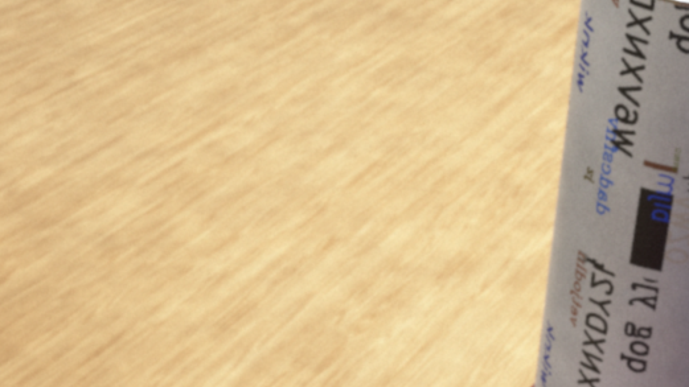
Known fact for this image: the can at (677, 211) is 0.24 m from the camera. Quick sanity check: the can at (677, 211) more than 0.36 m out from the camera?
nope
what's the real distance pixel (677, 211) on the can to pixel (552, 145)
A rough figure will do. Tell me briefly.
I get 1.31 m.
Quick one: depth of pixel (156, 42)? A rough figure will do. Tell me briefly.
1.73 m from the camera.
